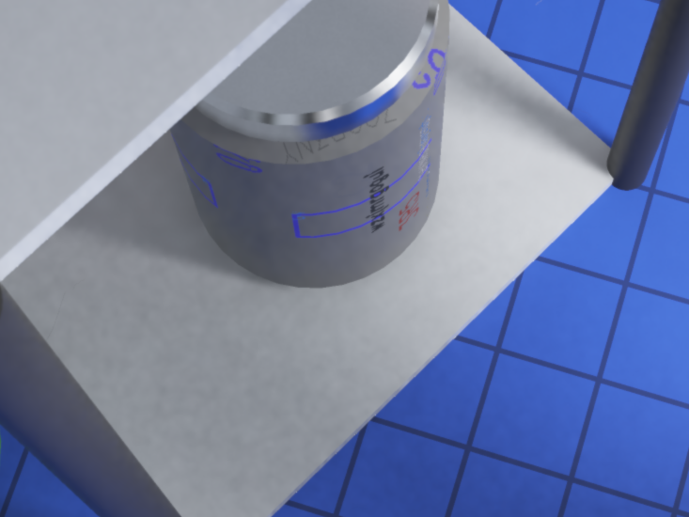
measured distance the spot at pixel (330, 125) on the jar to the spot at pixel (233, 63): 18 cm
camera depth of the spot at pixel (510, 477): 52 cm
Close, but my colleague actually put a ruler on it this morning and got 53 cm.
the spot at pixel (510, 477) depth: 53 cm
